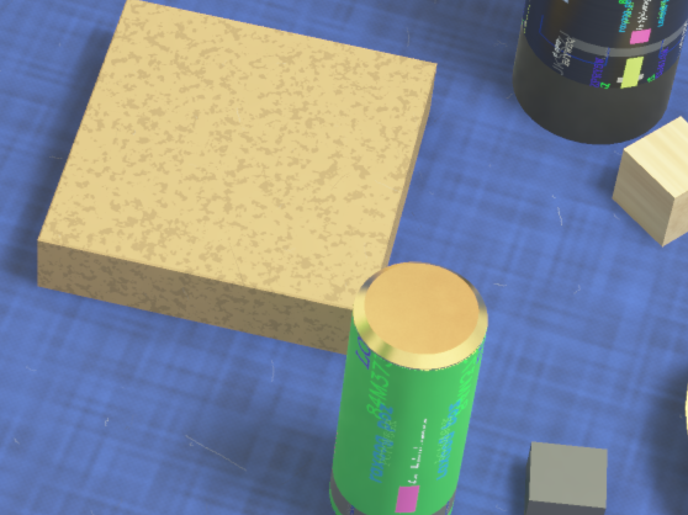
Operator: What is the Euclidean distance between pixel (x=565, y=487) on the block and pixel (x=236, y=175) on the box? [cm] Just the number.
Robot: 20.8
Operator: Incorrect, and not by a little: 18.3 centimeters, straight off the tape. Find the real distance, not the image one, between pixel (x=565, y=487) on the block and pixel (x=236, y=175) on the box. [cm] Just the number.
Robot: 18.3
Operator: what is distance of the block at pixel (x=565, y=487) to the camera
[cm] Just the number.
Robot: 108.5
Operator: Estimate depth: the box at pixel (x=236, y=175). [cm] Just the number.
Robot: 114.9
